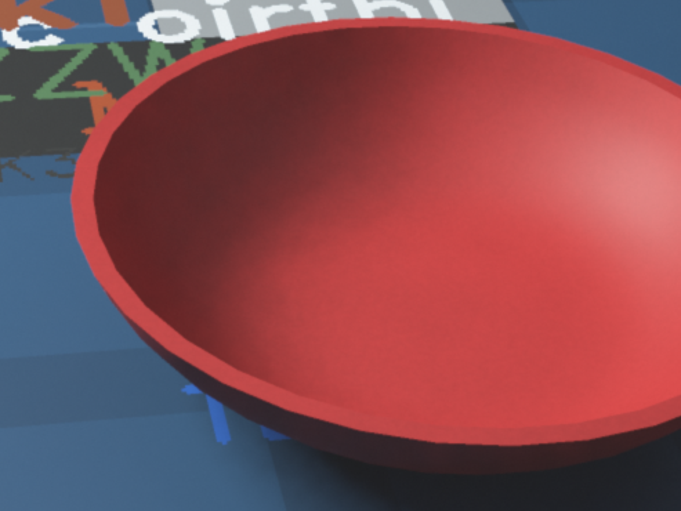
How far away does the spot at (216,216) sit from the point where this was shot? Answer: 268mm
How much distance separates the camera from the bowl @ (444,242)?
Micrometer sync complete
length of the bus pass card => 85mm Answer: 273mm
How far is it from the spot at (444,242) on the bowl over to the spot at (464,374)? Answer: 31mm
